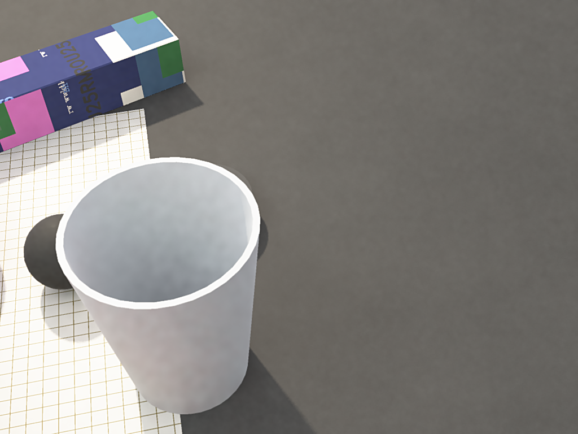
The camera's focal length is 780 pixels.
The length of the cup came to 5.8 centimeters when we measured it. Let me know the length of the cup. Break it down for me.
True size = 5.8 cm (your figure)
Answer: 5.8 cm
